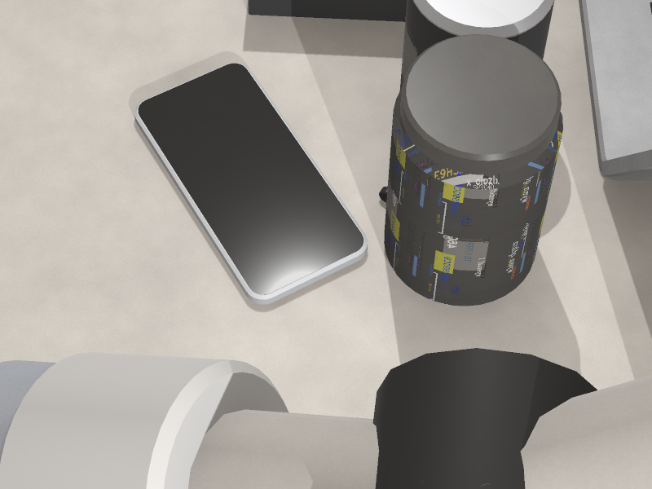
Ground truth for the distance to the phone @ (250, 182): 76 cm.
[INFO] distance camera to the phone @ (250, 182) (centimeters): 76
